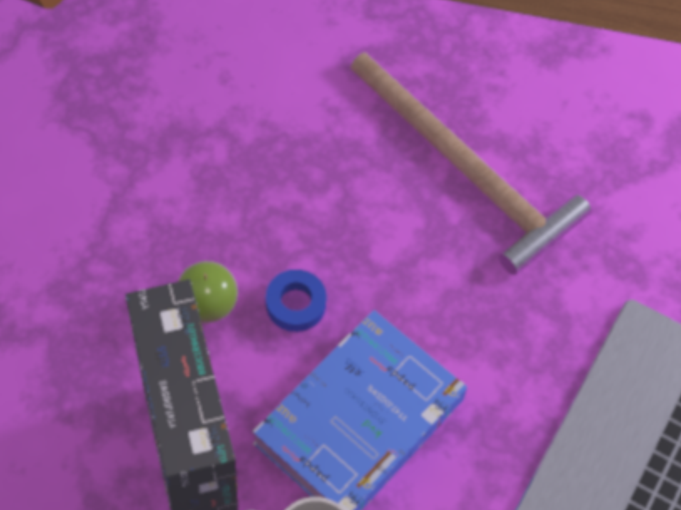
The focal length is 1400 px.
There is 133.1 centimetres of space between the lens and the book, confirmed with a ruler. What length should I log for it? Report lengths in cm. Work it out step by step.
Depth ≈ 133.1 cm (your figure)
Endpoints: (297, 482), (421, 348)
Span in pixels = √((421 − 297)² + (482 − 348)²) = 183 px
True span = depth × span in pixels ÷ focal length = 133.1 × 183 ÷ 1400 = 17.4 cm
